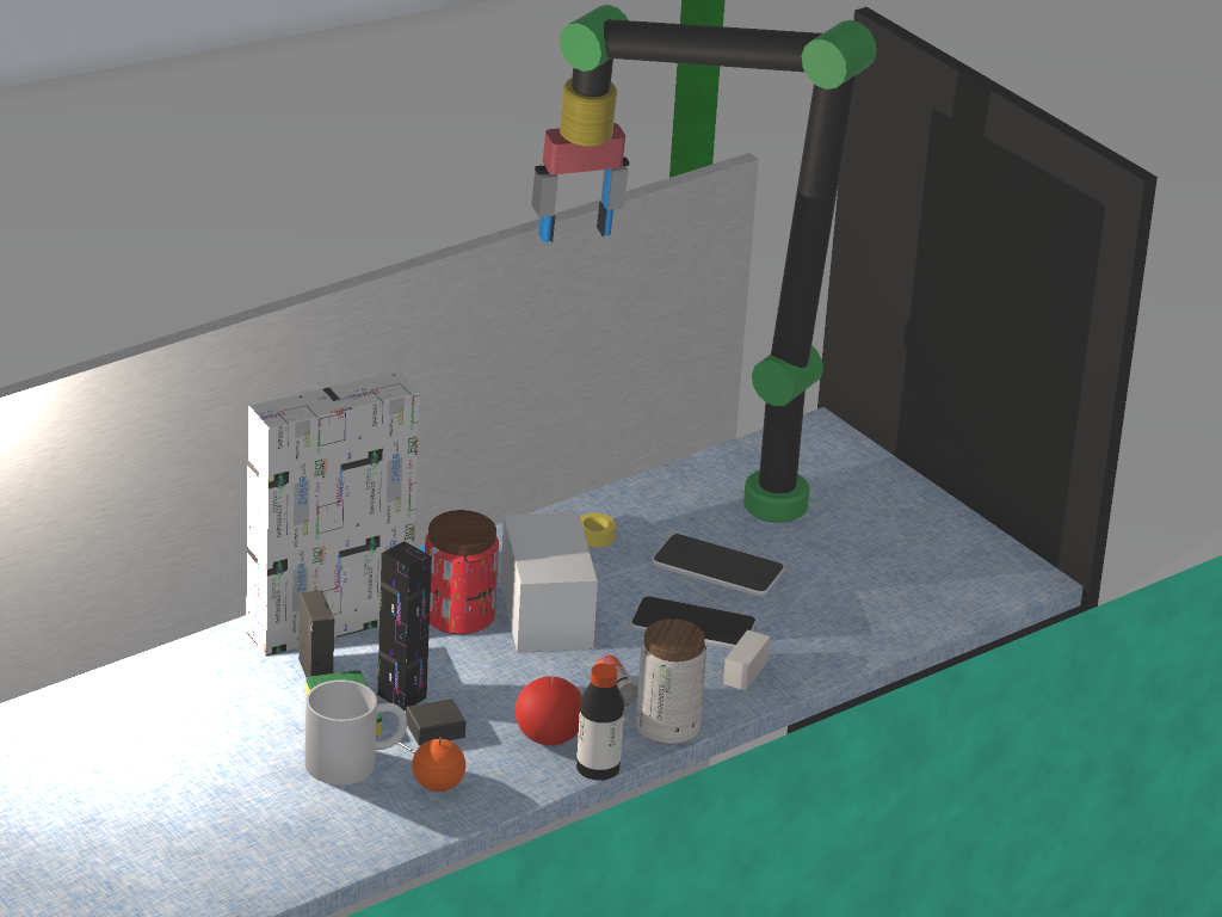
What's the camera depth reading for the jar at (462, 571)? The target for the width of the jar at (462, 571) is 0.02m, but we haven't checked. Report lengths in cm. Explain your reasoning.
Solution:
Real span ≈ 7.8 cm
Endpoints: (431, 572), (497, 572)
Span in pixels = 497 - 431 = 66 px
Focal length ≈ 4150 px
Depth = focal length * real span / span in pixels = 4150 * 7.8 / 66 = 490.5 cm
